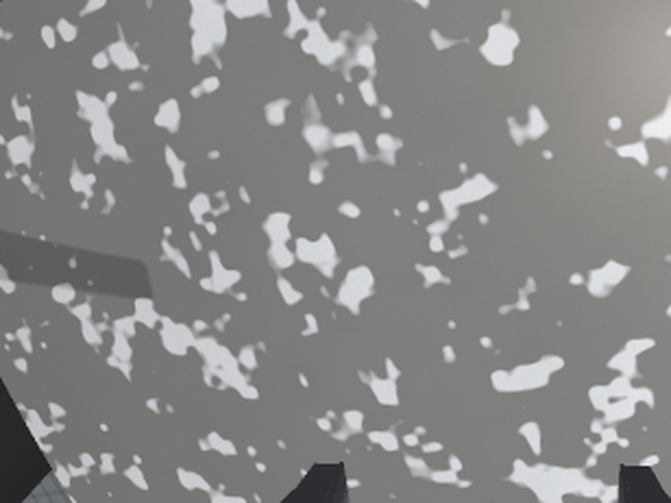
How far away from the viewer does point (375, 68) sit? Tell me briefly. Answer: Looks like 17.4cm.
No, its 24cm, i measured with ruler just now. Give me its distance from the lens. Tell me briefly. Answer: According to the information above, 24cm.
